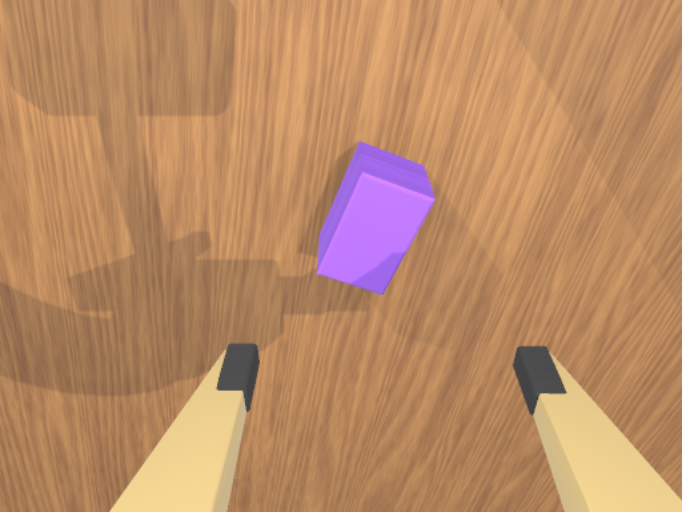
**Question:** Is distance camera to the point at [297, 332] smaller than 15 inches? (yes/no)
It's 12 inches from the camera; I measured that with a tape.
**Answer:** yes

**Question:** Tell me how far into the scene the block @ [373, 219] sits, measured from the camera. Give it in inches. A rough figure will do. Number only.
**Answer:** 9

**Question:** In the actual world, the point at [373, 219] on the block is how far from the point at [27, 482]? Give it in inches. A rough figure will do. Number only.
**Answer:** 14

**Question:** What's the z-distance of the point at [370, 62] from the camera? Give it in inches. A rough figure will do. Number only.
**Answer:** 9

